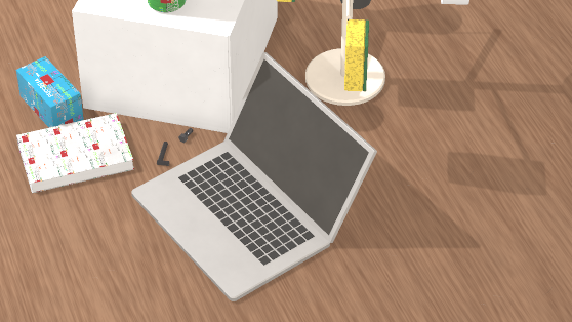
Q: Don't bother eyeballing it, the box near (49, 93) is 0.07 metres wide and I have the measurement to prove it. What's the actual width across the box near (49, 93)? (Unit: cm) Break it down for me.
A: Real size = 7.0 cm (your figure)
No estimate is needed, so the answer is 7.0 cm.
